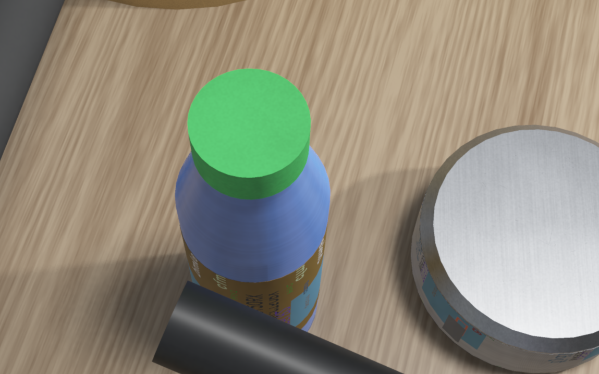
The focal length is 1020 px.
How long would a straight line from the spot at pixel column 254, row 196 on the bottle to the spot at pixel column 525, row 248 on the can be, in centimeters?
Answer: It's about 13.1 cm.
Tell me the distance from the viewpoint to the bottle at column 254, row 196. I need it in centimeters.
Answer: Depth: 25.2 cm.
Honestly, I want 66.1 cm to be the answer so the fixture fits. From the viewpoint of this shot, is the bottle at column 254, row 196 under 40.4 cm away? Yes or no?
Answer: yes
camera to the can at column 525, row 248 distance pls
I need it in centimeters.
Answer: I'd say 34.8 cm.
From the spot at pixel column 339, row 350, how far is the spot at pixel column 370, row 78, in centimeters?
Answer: roughly 18.5 cm
